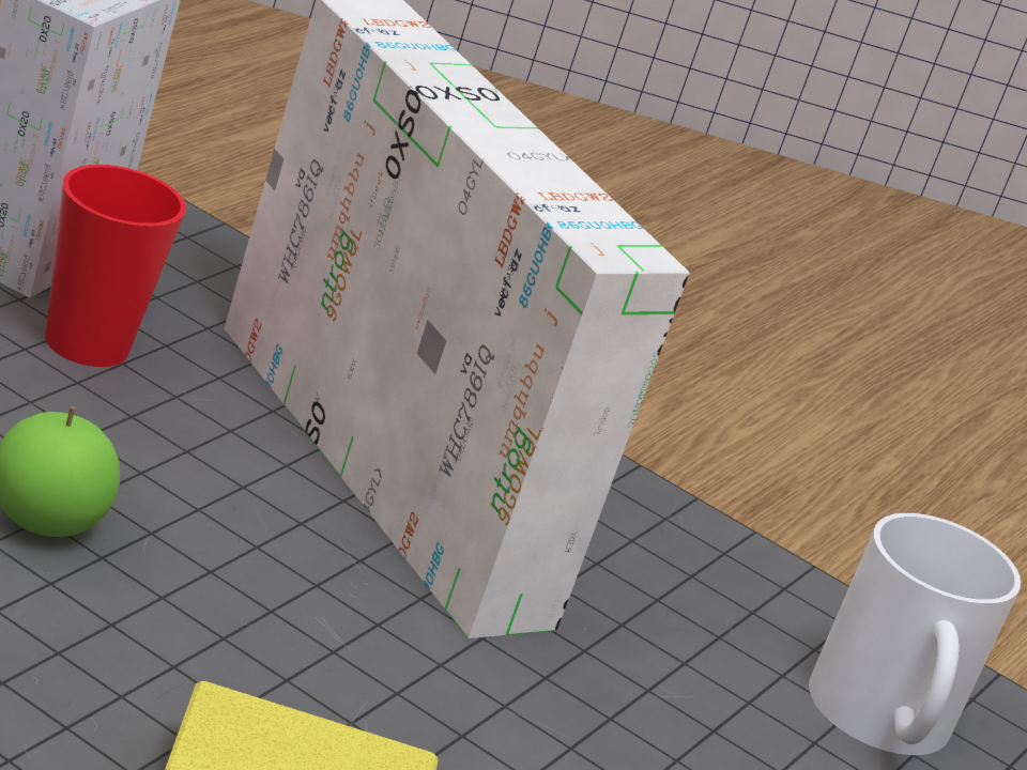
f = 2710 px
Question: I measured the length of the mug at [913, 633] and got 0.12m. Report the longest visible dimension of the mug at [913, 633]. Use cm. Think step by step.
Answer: Actual span ≈ 12.0 cm (from the question)
No estimate is needed, so the answer is 12.0 cm.
